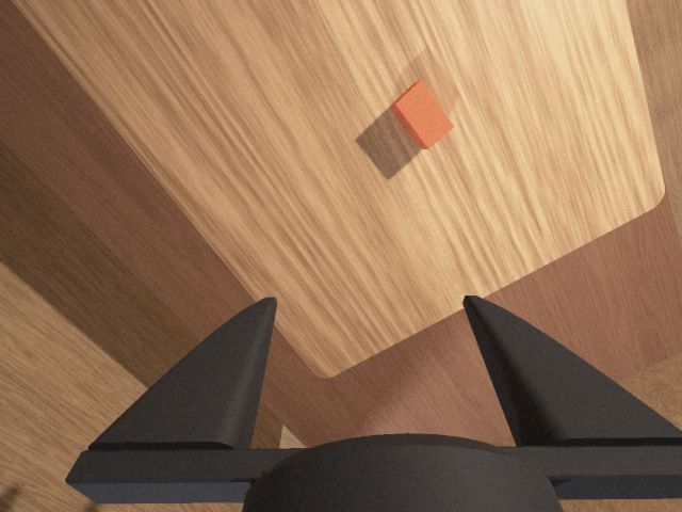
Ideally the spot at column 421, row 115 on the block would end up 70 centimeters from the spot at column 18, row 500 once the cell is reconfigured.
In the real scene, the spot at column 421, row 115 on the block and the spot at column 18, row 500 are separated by 51.8 centimeters, point to point.
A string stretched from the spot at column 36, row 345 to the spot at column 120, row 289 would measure 16.2 centimeters.
